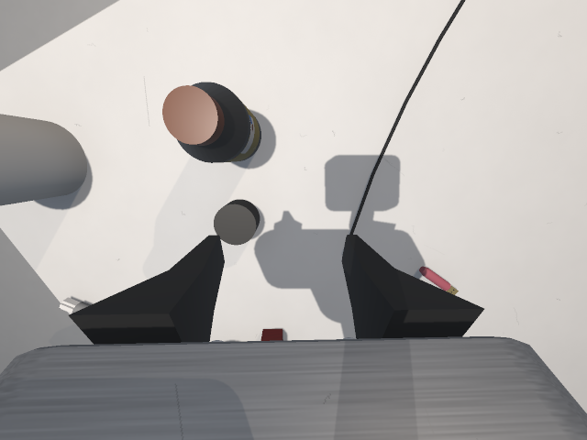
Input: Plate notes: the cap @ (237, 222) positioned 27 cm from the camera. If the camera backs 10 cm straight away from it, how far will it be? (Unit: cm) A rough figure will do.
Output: 37 cm
